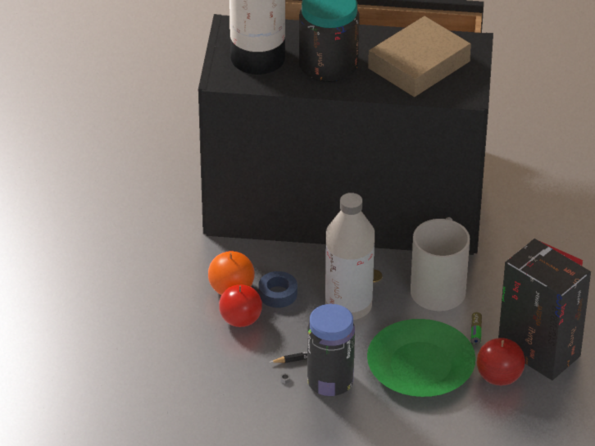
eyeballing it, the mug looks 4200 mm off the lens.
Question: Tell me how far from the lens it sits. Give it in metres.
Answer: 3.22

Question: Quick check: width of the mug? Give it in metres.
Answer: 0.08

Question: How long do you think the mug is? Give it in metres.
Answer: 0.13

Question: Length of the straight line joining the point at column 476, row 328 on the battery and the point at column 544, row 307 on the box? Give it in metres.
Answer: 0.15

